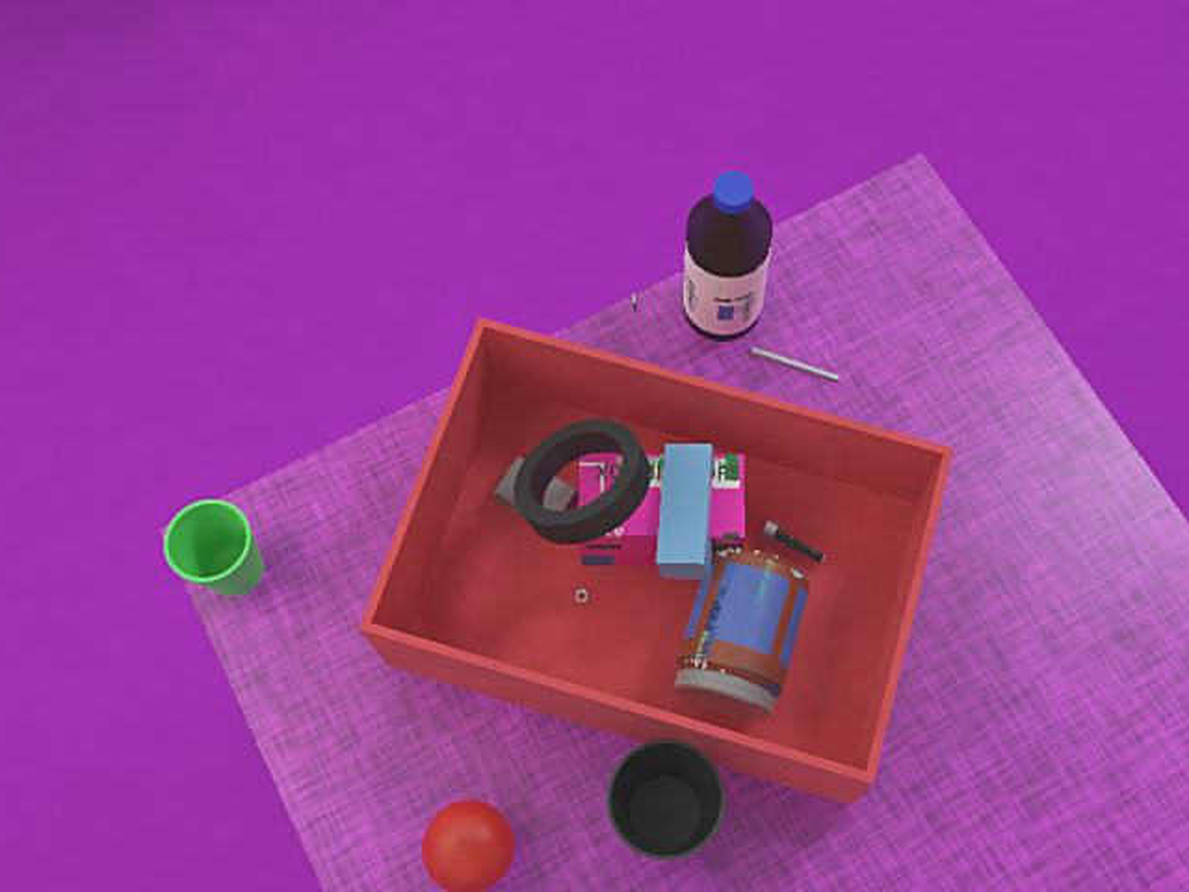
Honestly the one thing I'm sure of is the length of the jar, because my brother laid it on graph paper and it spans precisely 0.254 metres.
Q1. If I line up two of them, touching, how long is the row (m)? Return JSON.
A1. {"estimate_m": 0.508}

